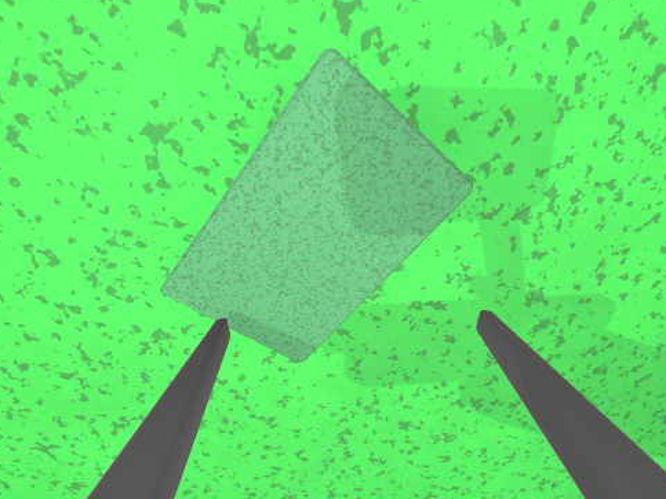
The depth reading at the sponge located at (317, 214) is 3.5 inches.
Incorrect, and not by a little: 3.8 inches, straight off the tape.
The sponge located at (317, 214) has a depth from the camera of 3.8 inches.
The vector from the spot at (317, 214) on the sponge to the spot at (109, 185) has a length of 3.2 inches.
